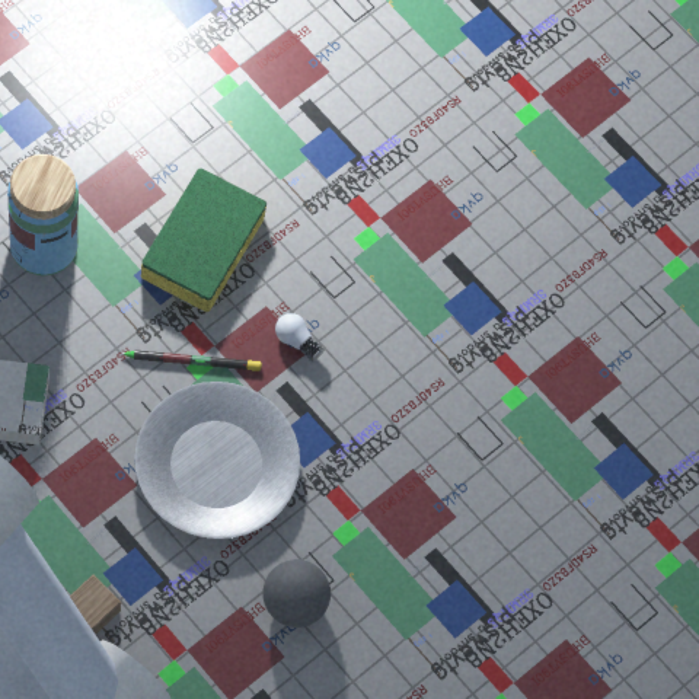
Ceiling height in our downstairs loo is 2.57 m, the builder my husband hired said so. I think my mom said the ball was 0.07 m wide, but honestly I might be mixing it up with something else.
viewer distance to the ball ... 2.26 m
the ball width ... 0.06 m
